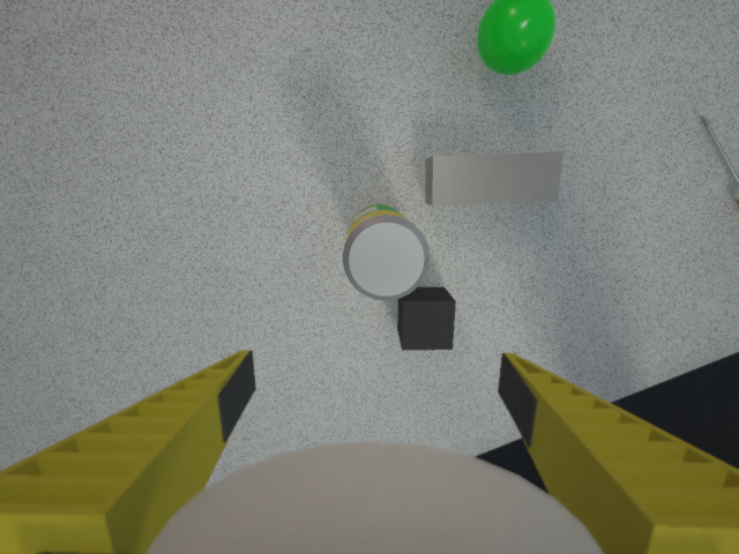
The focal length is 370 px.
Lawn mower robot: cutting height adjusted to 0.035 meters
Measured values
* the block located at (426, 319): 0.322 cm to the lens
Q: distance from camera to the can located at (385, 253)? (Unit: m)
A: 0.217 meters
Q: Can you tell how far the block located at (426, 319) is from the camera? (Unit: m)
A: Roughly 0.322 meters. The 0.322 cm figure must have the wrong number or unit.
